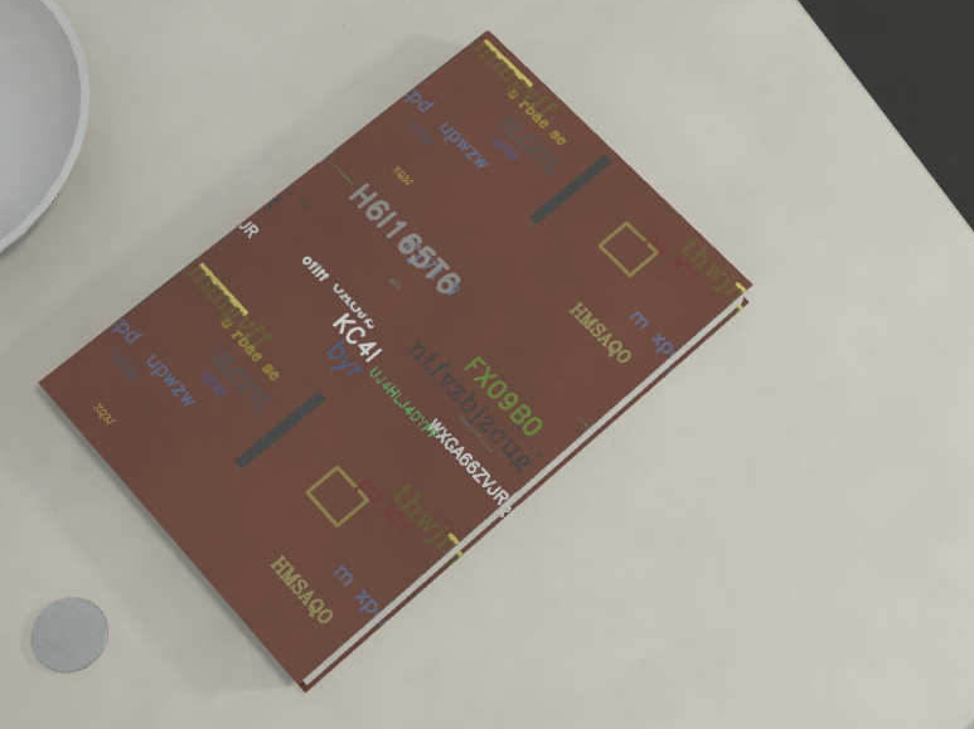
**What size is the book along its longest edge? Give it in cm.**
19.9 cm

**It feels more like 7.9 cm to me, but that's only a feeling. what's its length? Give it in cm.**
19.9 cm

